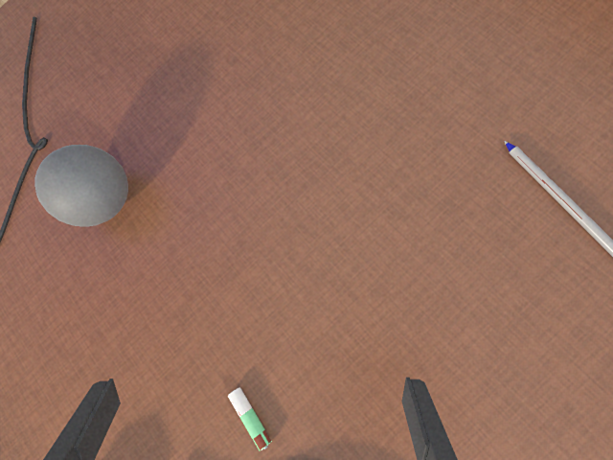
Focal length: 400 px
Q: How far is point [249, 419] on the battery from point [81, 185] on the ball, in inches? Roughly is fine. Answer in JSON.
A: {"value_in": 8}
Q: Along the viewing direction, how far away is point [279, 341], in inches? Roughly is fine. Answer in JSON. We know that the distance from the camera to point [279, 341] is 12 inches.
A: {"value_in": 12}
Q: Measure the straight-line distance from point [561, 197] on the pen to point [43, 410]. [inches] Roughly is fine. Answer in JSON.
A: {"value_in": 17}
